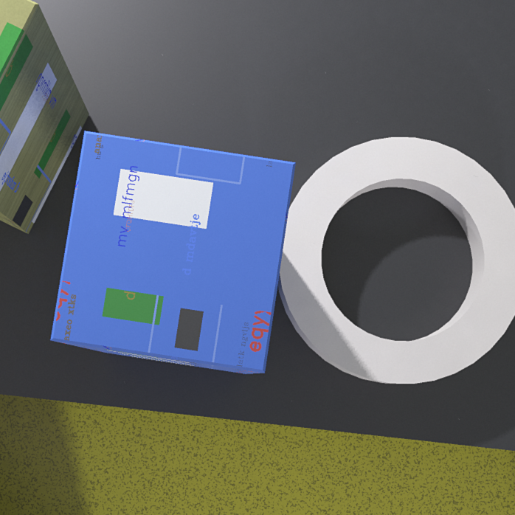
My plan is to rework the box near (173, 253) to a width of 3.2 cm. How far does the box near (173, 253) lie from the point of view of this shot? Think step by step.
True span ≈ 6.7 cm
Endpoints: (67, 237), (279, 269)
Span in the image = √((279 - 67)² + (269 - 237)²) = 214 px
Focal length ≈ 1150 px
Depth = focal length · true span / span in the image = 1150 · 6.7 / 214 = 36.0 cm
